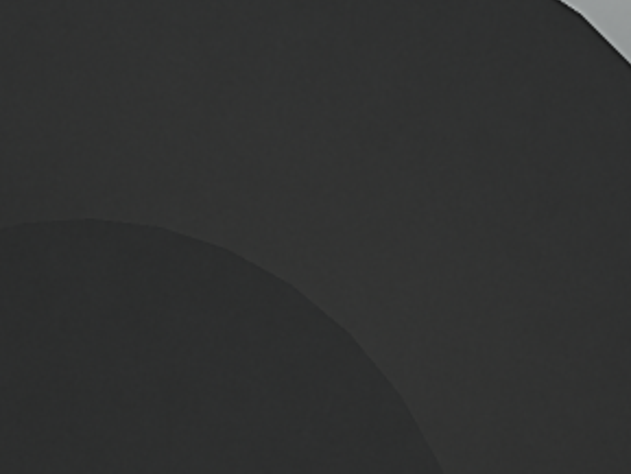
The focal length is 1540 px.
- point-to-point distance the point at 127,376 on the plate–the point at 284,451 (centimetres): 2
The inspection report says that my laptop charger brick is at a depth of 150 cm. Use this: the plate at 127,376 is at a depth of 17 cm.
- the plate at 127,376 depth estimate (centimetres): 17
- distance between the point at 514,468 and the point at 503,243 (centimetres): 2
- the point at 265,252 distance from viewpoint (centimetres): 17
